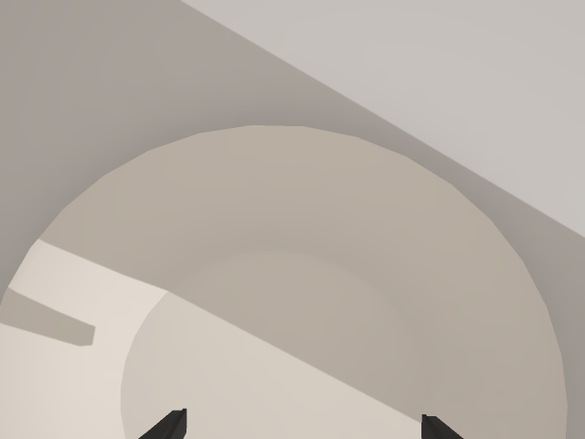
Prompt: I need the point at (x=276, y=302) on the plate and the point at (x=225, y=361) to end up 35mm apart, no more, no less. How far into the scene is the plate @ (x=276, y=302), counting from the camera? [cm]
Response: ~15.3 cm

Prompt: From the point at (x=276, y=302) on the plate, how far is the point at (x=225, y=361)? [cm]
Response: ~2.7 cm

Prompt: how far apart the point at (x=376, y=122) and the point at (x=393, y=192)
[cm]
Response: ~2.8 cm

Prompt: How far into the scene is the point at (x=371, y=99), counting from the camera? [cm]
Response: ~15.2 cm

